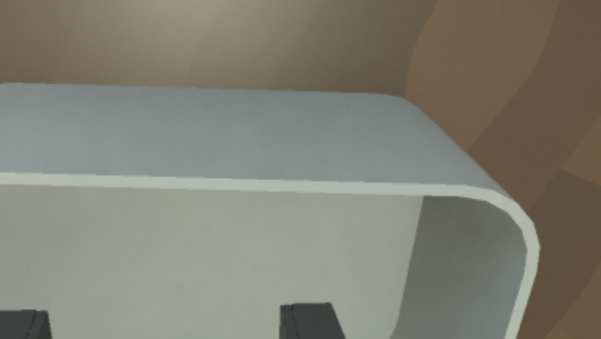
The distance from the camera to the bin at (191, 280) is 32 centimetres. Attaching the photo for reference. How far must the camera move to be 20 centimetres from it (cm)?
Going by the figure you gave, it's 12 centimetres.
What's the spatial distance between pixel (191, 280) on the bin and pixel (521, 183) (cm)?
It comes to 17 centimetres.
